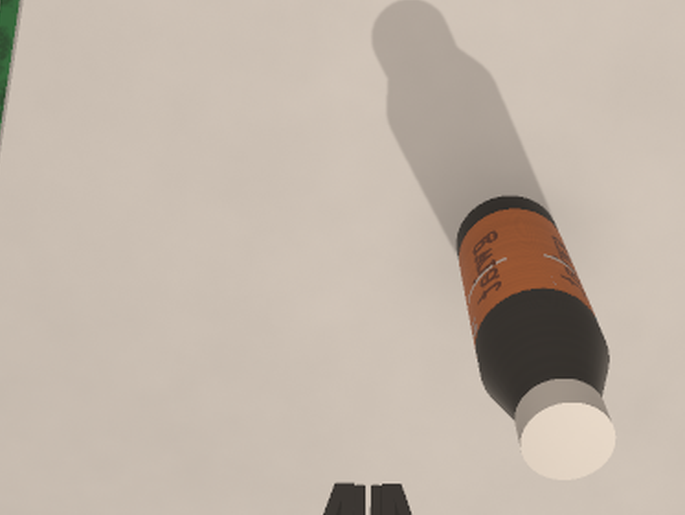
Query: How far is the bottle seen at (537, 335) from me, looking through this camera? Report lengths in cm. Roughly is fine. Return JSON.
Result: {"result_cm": 32}
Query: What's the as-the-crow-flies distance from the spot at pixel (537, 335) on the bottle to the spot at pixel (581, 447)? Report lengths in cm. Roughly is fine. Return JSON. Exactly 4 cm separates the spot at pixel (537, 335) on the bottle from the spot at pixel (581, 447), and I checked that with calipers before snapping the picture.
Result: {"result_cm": 4}
